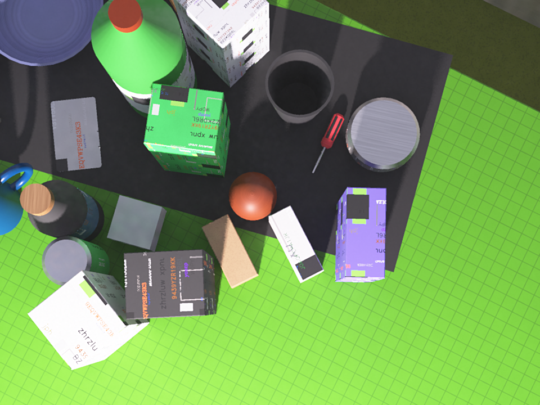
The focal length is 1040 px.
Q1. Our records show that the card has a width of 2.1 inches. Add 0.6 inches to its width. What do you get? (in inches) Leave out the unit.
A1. 2.7

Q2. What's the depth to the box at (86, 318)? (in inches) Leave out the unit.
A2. 39.9

